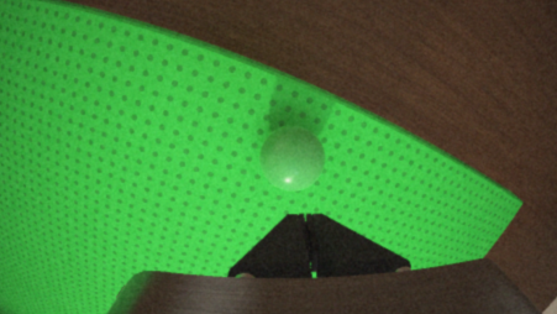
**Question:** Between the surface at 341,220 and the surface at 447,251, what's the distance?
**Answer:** The Euclidean distance from the surface at 341,220 to the surface at 447,251 measures 15.1 cm.

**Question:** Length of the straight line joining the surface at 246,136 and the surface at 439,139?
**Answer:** A string stretched from the surface at 246,136 to the surface at 439,139 would measure 109.9 cm.

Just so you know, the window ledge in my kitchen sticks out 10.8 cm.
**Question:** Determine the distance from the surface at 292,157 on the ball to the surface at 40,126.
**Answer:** As the crow flies, the surface at 292,157 on the ball to the surface at 40,126 is 21.2 cm.

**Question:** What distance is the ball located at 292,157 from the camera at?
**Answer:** The range from the camera to the ball located at 292,157 is 16.3 cm.

